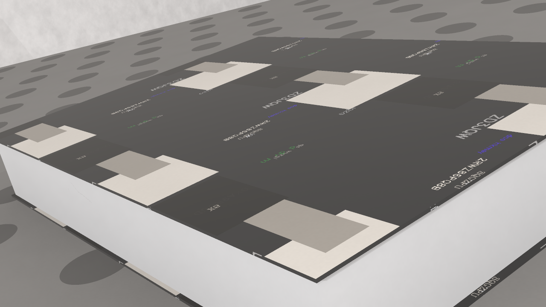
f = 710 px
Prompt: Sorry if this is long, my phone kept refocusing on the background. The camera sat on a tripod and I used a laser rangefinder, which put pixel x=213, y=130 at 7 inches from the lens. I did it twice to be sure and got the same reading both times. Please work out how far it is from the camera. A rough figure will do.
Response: 7 inches

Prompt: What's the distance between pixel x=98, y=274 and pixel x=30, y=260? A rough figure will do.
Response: Approx. 1 inch

